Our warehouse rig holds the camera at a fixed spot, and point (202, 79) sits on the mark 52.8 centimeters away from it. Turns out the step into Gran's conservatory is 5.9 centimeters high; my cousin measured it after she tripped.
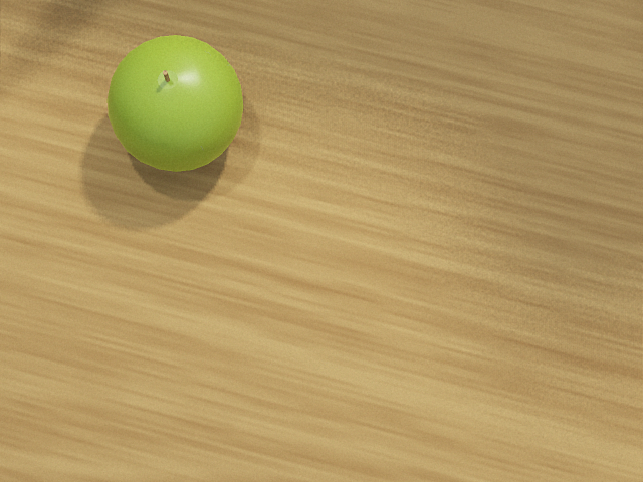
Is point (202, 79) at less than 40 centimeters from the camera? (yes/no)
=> No.
